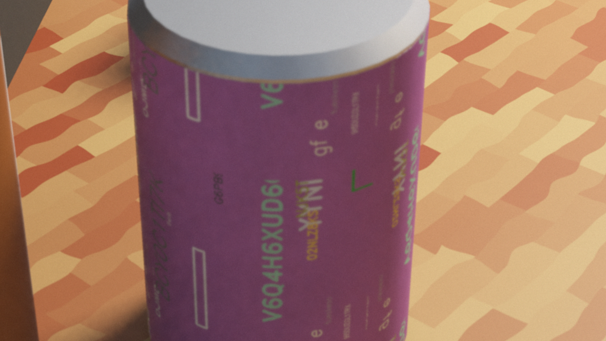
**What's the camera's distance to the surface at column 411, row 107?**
337 millimeters

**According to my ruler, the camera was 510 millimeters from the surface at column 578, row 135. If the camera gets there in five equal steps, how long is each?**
102 millimeters

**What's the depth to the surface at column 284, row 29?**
336 millimeters

